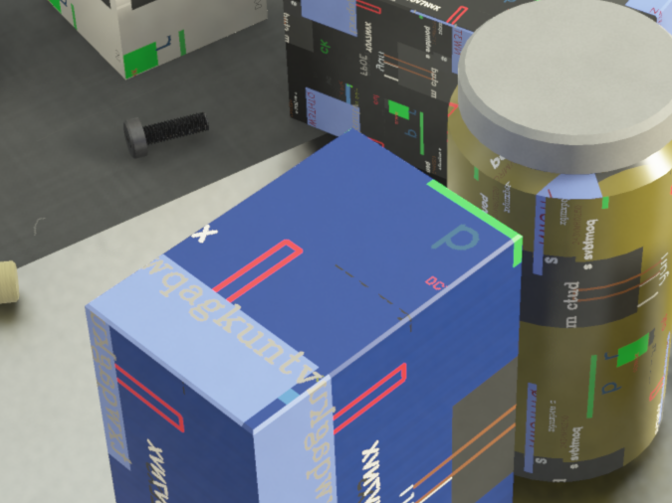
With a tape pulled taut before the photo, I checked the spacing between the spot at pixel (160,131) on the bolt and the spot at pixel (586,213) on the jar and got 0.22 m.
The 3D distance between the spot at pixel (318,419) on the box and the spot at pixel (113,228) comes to 0.254 m.
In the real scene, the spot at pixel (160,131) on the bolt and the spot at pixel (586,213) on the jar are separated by 0.22 m, point to point.
